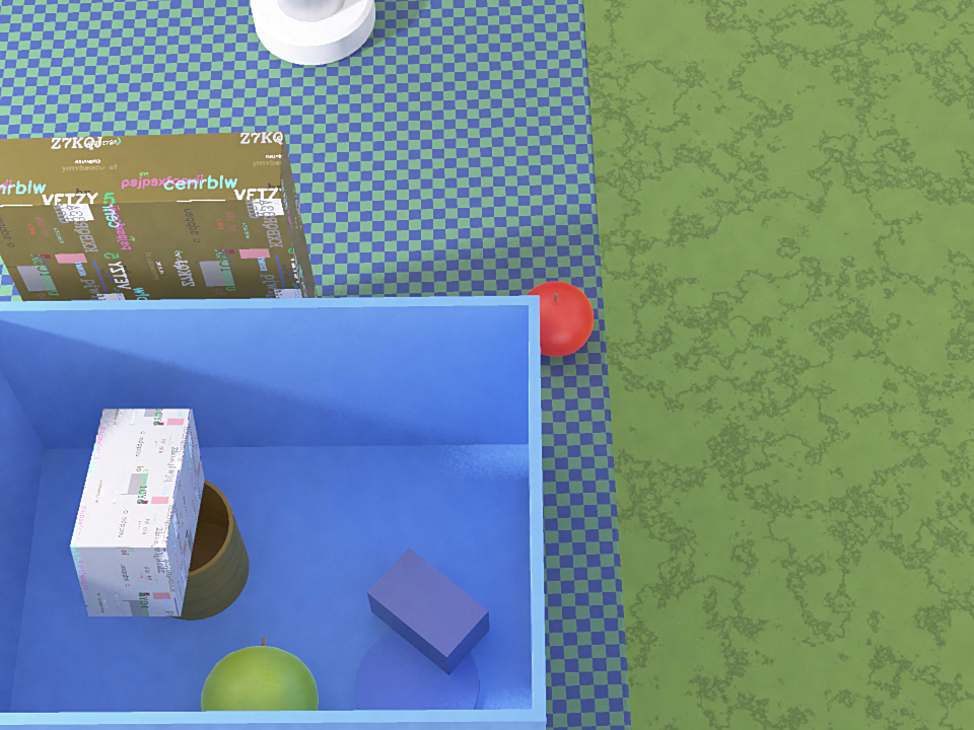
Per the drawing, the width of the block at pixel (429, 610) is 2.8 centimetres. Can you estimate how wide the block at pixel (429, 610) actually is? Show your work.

Actual span = 2.8 cm (as stated)
There's nothing to calculate: the width is 2.8 cm.
